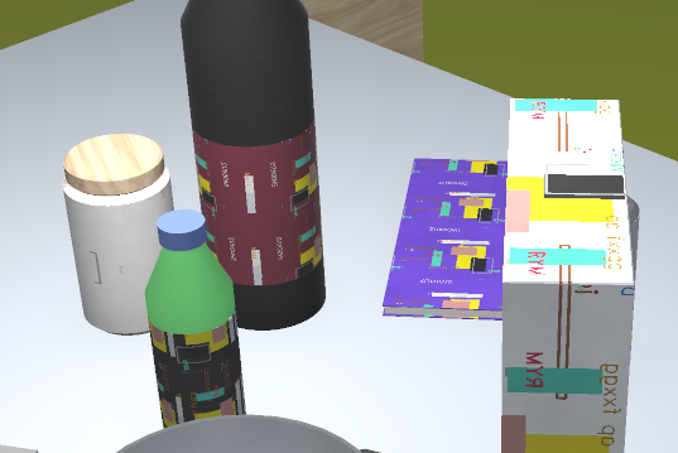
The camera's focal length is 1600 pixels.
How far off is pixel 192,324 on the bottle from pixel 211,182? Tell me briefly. Looks like 16 cm.
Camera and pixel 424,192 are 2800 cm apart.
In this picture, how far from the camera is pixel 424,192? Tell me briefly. It looks closer to 135.6 cm, so I'd double-check that 2800 cm.
